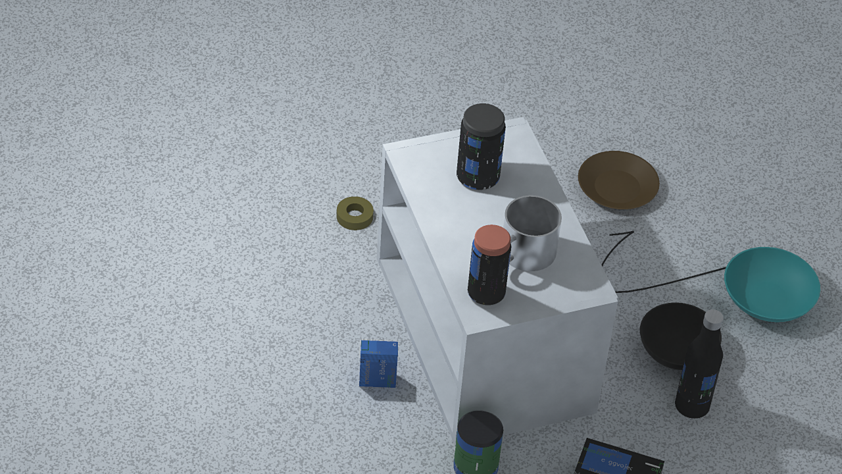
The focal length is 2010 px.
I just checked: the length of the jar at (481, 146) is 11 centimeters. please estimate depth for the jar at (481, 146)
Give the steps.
True span = 11.0 cm (from the question)
Endpoints: (477, 189), (485, 103)
Span in pixels = √((485 − 477)² + (189 − 103)²) = 86 px
Depth = focal length × true span ÷ span in pixels = 2010 × 11.0 ÷ 86 = 257.1 cm
